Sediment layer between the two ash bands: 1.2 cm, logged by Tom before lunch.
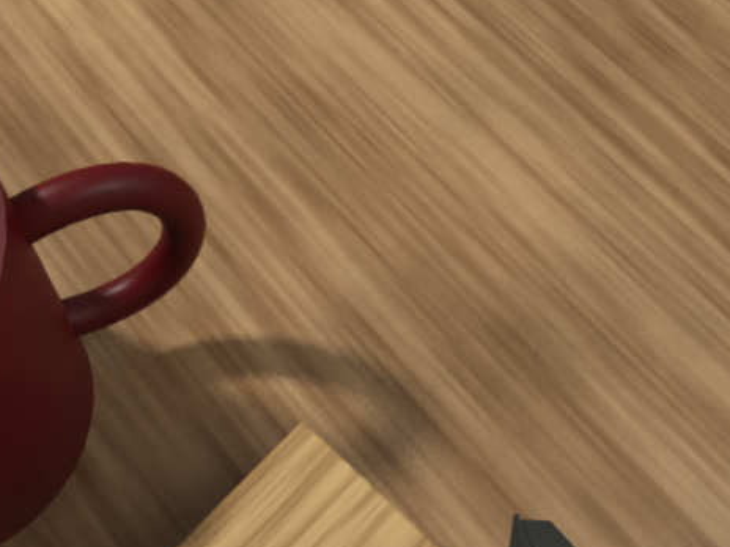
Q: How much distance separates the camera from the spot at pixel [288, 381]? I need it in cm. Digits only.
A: 24
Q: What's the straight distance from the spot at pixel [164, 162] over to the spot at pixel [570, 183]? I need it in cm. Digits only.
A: 11.7
